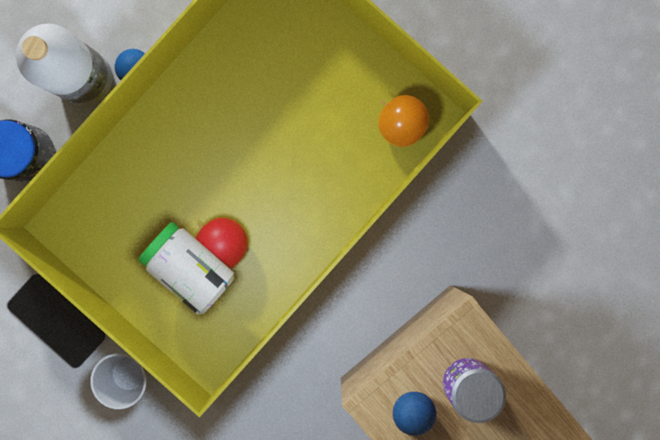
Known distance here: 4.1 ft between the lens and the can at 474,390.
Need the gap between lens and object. 4.1 ft
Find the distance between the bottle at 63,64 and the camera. 4.5 ft
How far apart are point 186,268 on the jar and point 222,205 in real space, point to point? 0.5 ft
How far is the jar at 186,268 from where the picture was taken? 4.8 ft
